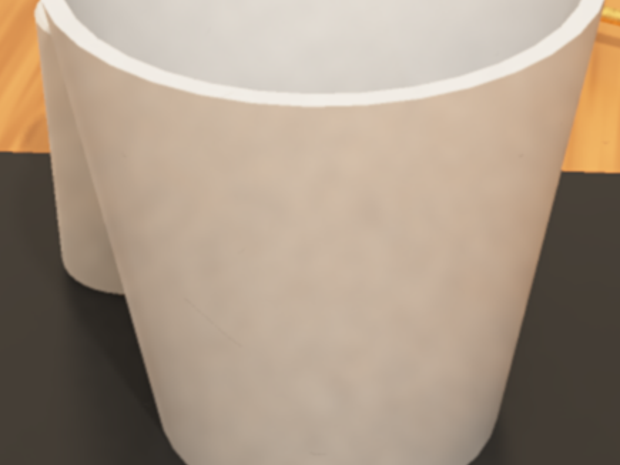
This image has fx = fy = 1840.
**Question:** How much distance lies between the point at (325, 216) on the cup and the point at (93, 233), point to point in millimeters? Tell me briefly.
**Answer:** Somewhere around 95 millimeters.

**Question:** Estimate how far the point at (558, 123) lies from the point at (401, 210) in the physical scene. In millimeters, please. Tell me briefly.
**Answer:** That's roughly 28 millimeters.

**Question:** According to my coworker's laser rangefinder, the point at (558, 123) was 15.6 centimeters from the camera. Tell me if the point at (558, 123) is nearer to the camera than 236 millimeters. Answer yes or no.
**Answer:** Yes.

